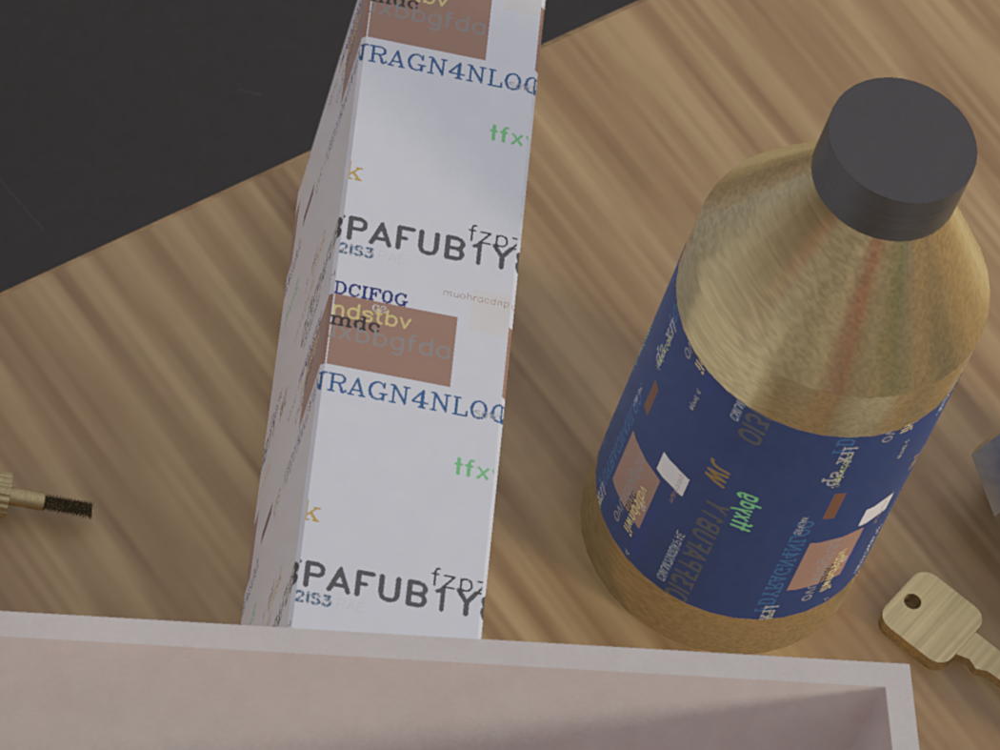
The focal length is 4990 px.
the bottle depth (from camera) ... 982 mm.
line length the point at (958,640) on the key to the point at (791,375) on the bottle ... 117 mm.
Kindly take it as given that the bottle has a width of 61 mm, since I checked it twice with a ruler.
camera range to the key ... 1085 mm.
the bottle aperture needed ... 61 mm.
